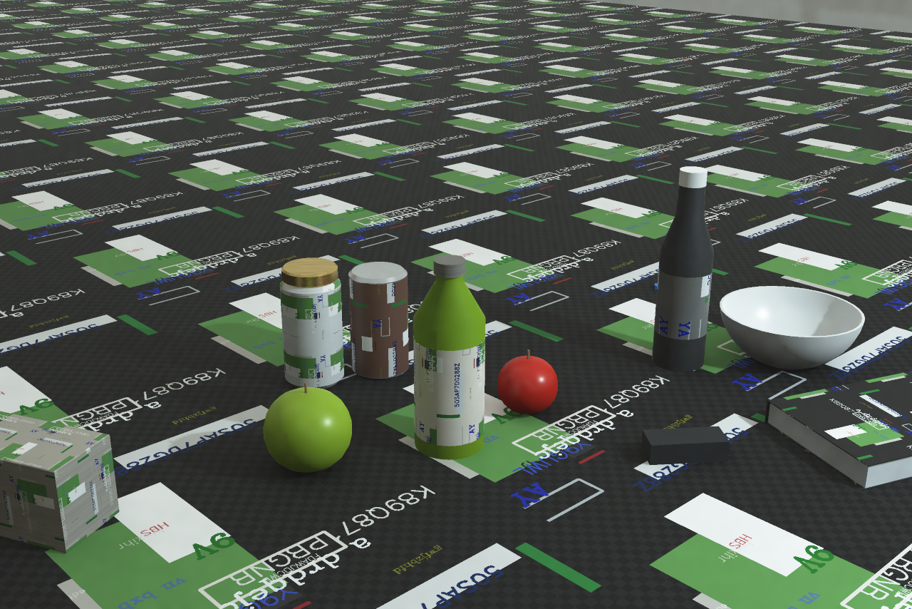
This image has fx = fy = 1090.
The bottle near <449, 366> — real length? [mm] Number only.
201
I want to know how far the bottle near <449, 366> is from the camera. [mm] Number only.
1027
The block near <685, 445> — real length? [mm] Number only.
84
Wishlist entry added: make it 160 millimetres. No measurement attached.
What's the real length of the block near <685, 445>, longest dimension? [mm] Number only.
84
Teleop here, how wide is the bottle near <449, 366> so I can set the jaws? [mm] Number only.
67
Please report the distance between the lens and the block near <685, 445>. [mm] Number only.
1051
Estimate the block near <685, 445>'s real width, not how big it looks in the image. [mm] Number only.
35
